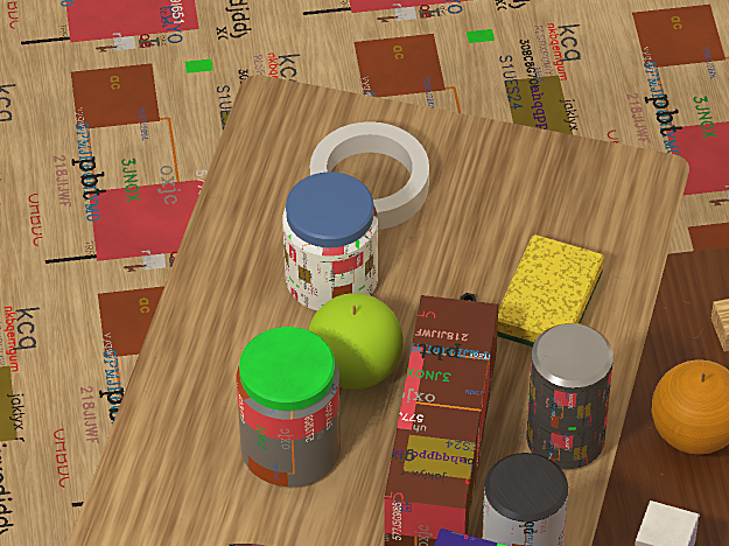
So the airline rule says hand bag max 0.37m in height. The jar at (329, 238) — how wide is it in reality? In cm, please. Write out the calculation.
Distance ≈ 259.8 cm
Opposite edges: (283, 242), (376, 238)
Span in pixels = √((376 - 283)² + (242 - 238)²) = 93 px
Focal length ≈ 3070 px
Actual span = distance · span in pixels / focal length = 259.8 · 93 / 3070 = 7.9 cm
